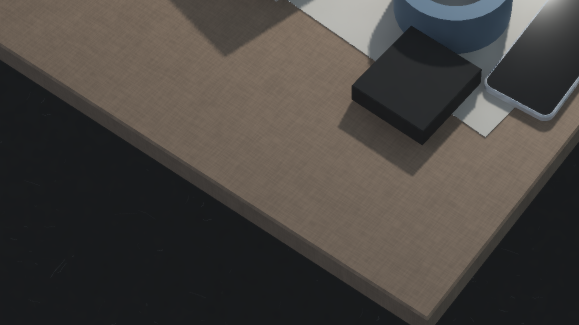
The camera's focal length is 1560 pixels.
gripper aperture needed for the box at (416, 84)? 0.08 m
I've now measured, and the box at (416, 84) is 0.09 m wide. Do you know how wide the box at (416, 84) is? 0.09 m
